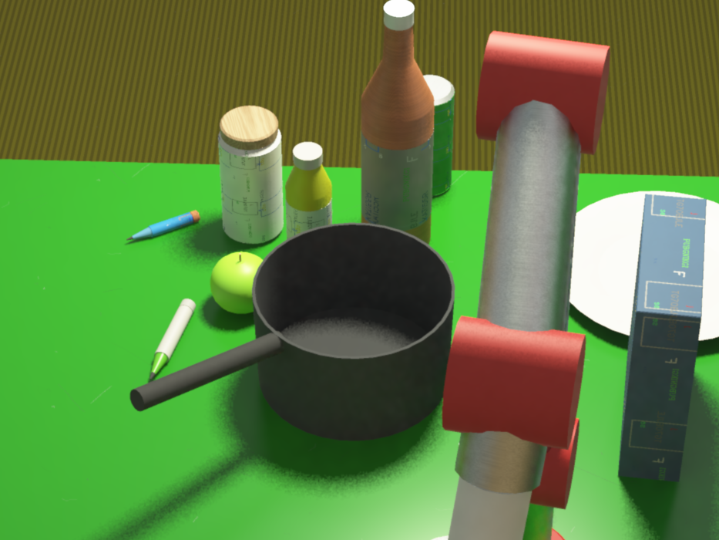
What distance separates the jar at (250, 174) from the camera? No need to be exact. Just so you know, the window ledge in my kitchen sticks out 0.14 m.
2.3 m
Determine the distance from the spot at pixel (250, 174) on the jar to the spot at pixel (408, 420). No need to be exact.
0.3 m
